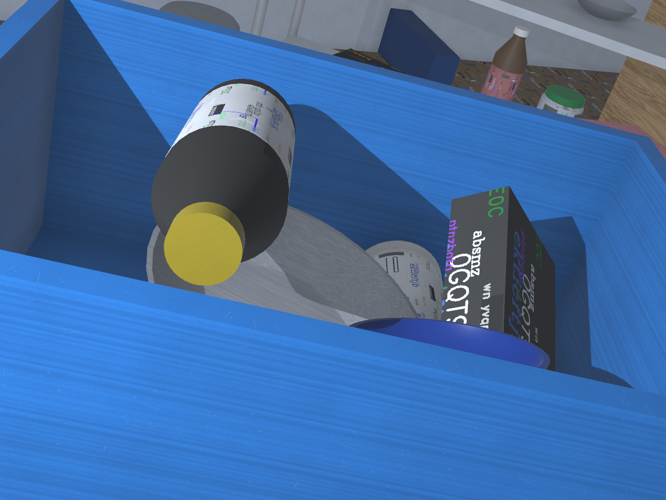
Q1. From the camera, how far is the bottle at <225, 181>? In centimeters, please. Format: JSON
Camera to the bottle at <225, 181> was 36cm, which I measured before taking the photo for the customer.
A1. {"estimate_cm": 36}

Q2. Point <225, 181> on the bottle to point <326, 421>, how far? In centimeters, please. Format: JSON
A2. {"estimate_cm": 10.8}

